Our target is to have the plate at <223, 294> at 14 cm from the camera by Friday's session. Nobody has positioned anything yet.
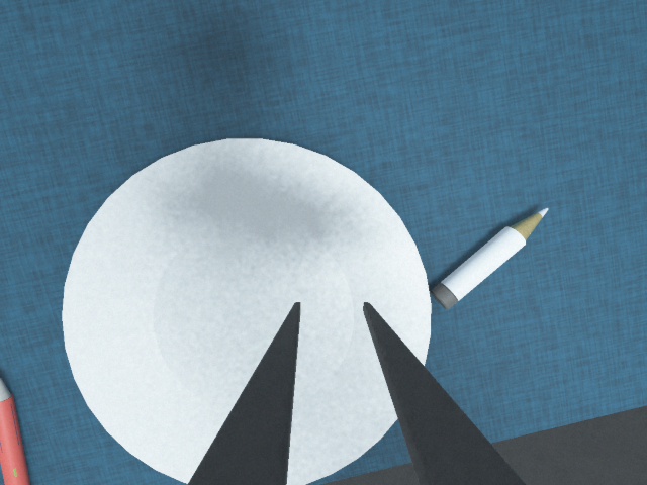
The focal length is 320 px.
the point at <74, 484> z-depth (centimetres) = 25.3
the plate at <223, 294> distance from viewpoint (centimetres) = 24
